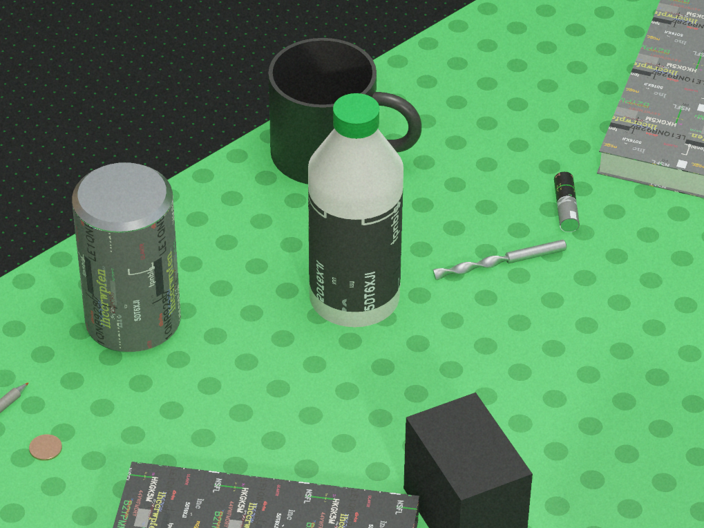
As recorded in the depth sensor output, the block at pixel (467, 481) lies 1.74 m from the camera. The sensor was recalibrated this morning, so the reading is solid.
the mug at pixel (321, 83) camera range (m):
2.13
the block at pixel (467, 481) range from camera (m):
1.74
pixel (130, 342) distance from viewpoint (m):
1.93
